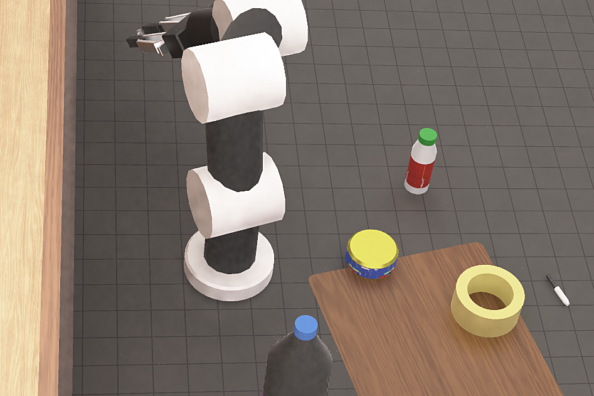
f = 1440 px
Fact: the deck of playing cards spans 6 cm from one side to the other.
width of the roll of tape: 11 cm
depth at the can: 234 cm
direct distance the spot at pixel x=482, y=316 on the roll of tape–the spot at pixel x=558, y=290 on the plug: 18 cm
